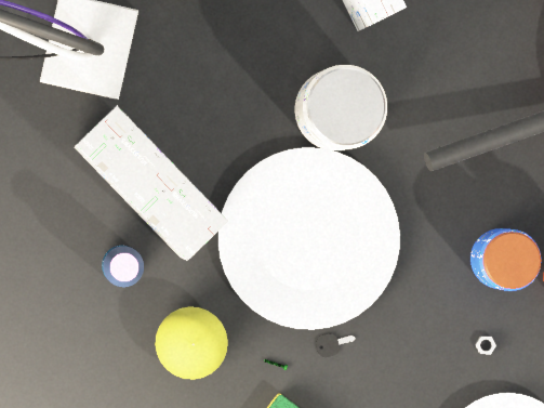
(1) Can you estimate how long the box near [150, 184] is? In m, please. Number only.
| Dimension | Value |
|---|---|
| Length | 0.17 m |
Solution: 0.17
